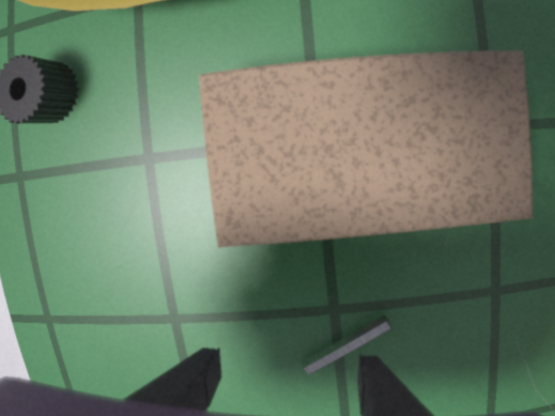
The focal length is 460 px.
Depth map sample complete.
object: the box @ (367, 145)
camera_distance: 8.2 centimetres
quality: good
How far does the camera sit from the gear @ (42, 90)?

Depth: 9.2 centimetres.

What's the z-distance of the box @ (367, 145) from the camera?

8.2 centimetres from the camera.

